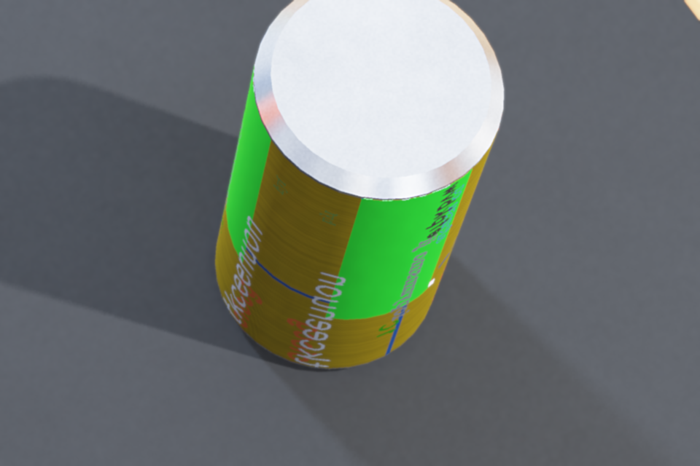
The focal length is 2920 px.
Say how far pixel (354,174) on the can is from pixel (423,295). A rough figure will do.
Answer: 9 centimetres
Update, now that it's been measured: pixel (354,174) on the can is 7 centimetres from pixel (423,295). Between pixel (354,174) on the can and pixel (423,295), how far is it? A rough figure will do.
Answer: 7 centimetres
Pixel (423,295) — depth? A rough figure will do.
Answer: 64 centimetres
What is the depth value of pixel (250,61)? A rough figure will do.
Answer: 69 centimetres
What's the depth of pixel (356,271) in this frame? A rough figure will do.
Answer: 61 centimetres
